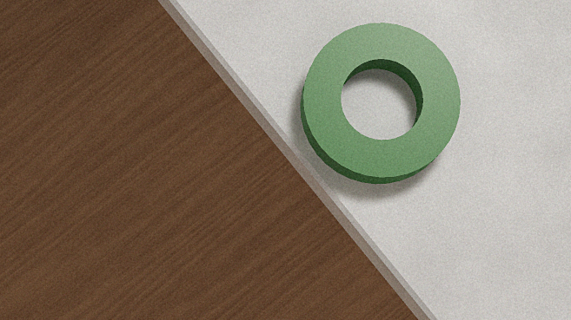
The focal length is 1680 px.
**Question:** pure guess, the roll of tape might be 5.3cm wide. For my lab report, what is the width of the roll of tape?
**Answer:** Looks like 6.2cm.

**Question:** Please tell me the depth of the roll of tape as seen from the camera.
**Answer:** About 65.6cm.

